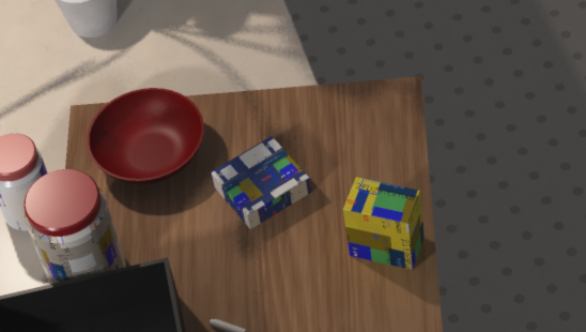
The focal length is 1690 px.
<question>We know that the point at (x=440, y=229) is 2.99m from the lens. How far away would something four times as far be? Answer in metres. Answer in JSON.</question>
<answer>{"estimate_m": 11.96}</answer>
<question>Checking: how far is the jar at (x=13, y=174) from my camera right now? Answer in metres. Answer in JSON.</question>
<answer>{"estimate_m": 1.87}</answer>
